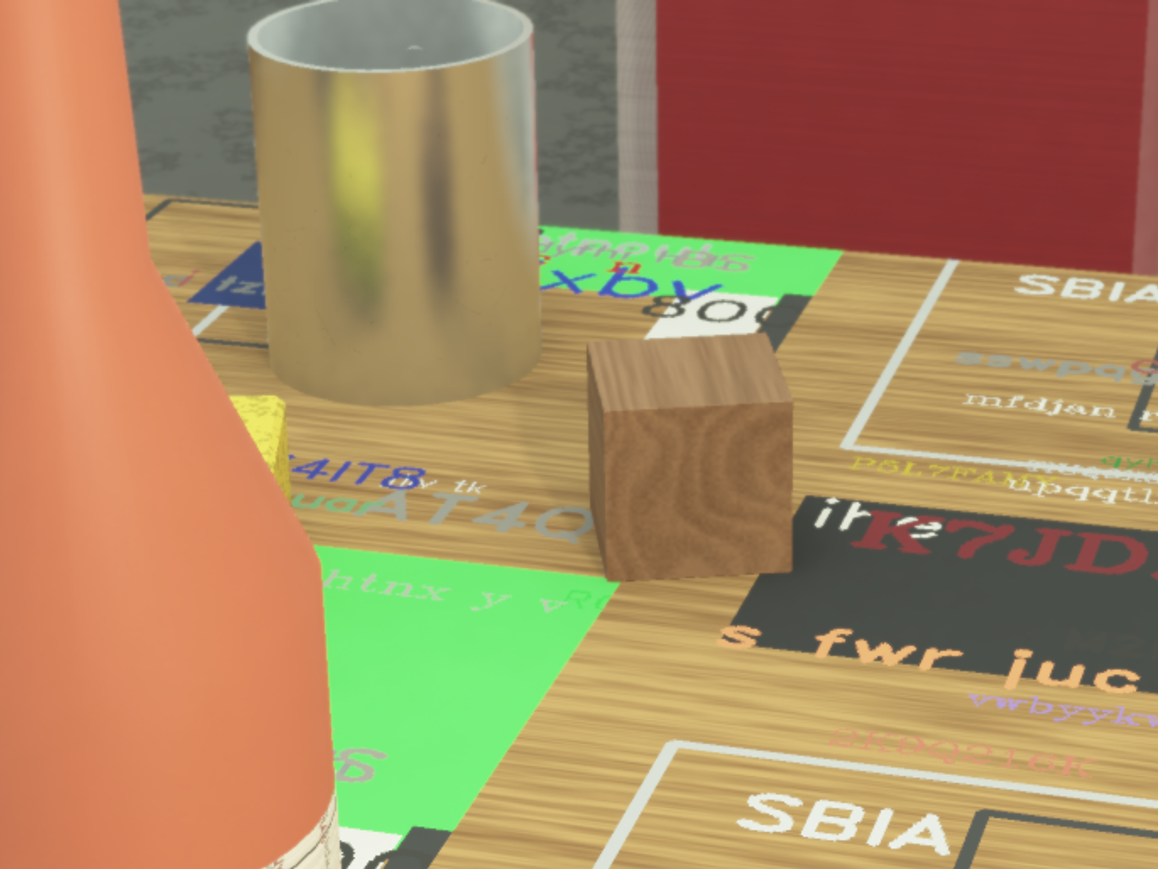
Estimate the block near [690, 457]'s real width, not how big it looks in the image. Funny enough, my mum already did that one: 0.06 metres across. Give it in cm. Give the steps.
Real size = 6.0 cm (your figure)
There's nothing to calculate: the width is 6.0 cm.
